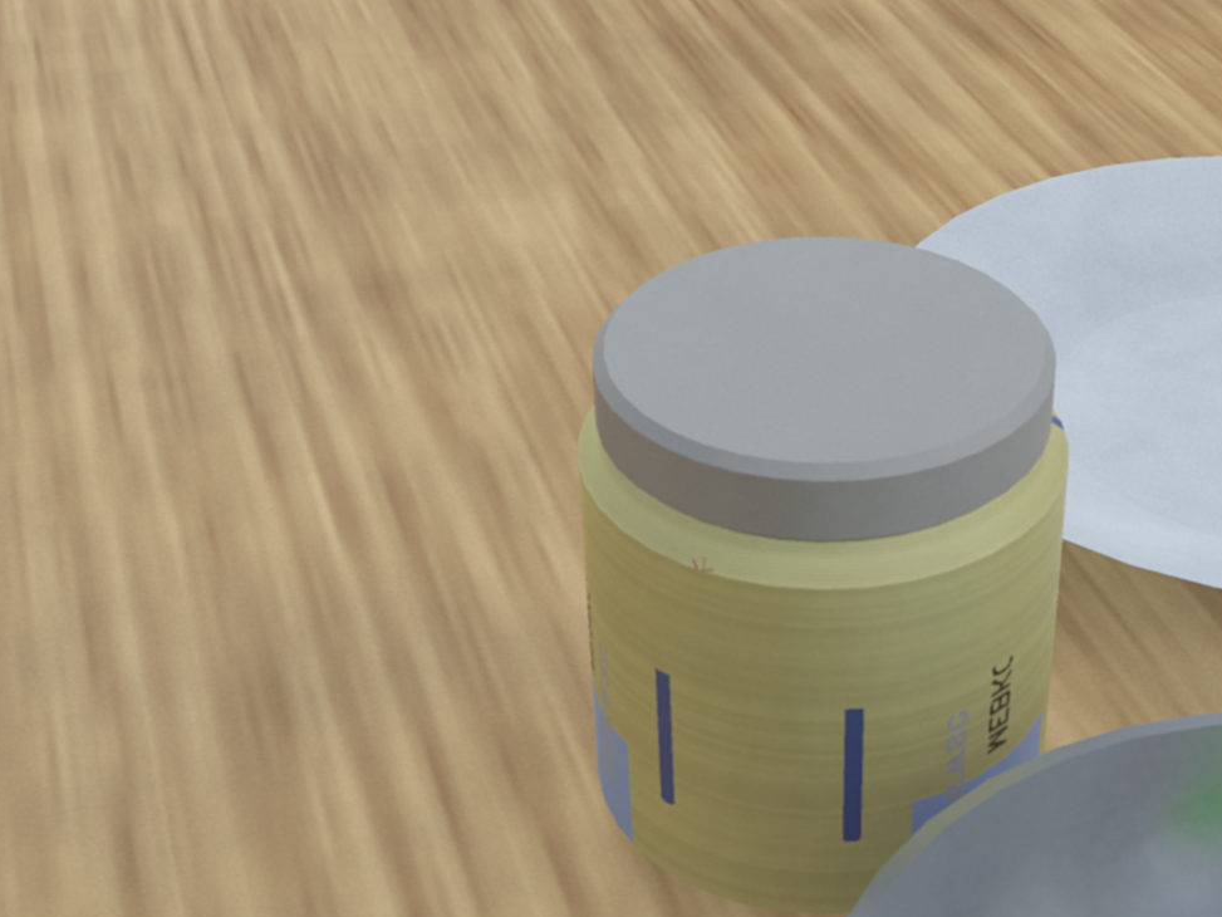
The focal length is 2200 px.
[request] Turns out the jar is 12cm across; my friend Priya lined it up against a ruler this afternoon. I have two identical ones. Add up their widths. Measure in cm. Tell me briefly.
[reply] Going by the figure you gave, it's 24cm.
